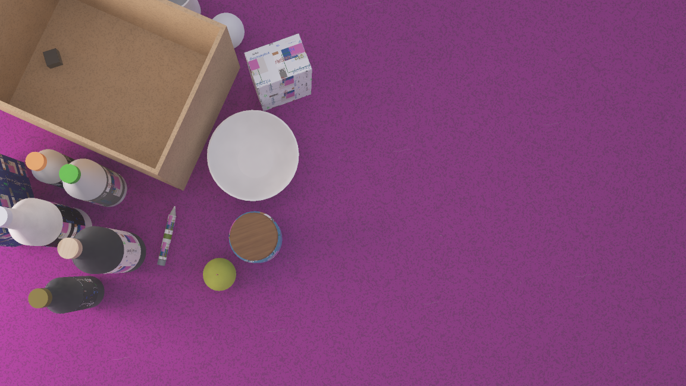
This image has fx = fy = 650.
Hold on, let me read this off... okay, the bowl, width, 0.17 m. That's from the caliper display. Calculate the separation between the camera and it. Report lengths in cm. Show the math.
Real span = 17.0 cm (your figure)
Edges: (207, 155), (298, 155)
Span in pixels = 298 - 207 = 91 px
Distance from the camera = focal length × real span / span in pixels = 650 × 17.0 / 91 = 121.4 cm
